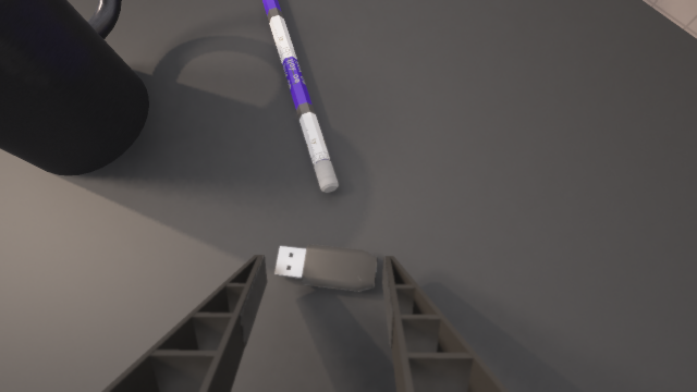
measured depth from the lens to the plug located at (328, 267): 156 millimeters
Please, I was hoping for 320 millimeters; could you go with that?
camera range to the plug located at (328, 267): 156 millimeters
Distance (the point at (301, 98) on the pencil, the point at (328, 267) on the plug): 83 millimeters
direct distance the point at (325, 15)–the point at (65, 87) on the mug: 129 millimeters
